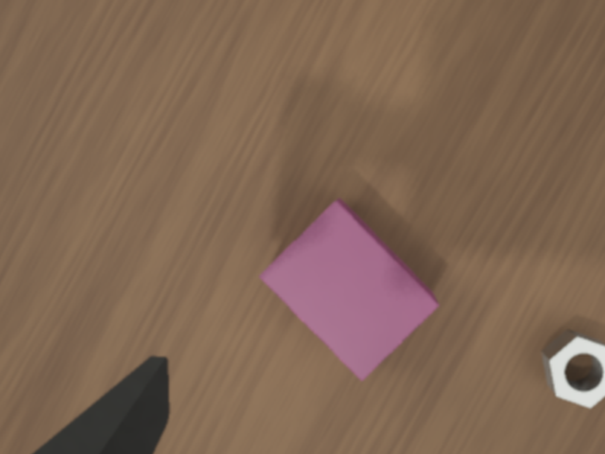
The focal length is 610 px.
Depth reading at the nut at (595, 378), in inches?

approx. 6.1 in

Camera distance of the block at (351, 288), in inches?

approx. 5.9 in

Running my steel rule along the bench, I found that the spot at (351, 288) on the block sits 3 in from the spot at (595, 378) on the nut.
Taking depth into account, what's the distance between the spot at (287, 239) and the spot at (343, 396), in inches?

approx. 2 in

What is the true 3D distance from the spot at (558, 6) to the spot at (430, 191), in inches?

approx. 2.6 in

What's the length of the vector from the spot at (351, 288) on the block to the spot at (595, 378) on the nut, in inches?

3 in

